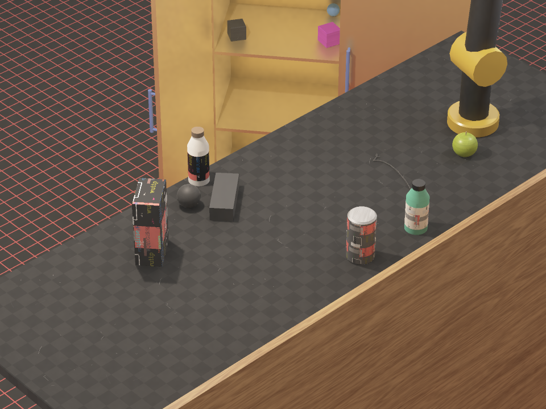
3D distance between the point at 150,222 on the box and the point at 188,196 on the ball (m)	0.23
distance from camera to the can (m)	3.87
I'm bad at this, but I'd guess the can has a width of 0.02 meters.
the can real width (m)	0.06
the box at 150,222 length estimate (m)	0.2
